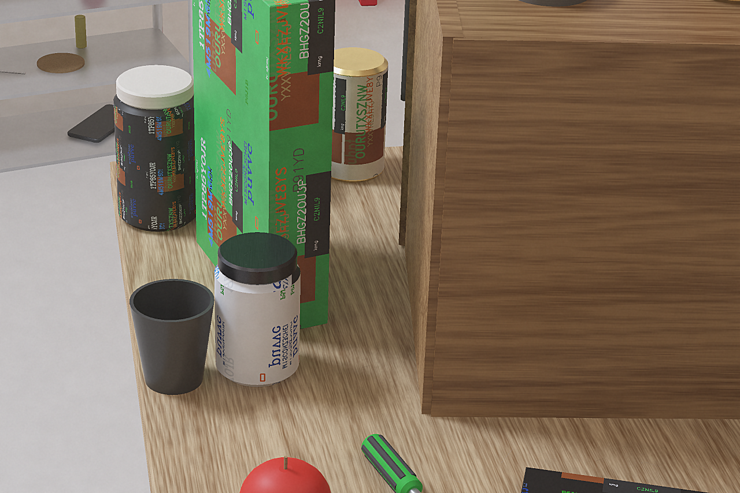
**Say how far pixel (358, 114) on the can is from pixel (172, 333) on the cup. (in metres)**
0.42m

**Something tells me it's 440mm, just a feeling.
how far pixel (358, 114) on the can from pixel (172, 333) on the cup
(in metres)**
0.42m

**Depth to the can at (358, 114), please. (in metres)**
1.72m

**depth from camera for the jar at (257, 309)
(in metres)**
1.39m

